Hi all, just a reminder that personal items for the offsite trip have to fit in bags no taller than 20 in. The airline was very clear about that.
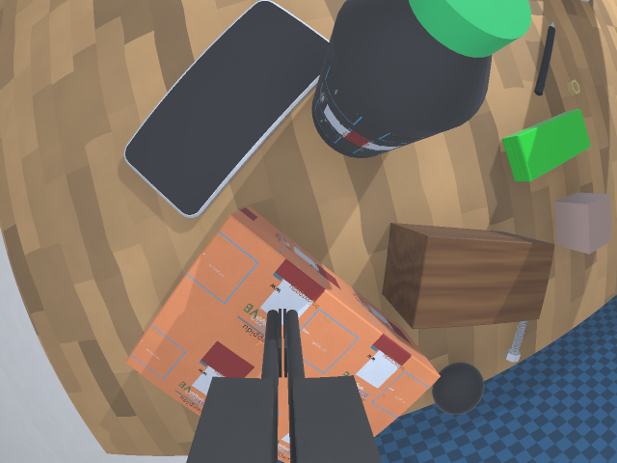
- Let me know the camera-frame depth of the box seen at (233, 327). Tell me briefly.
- Around 5.1 in.
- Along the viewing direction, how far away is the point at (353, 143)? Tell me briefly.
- Maybe 5.7 in.
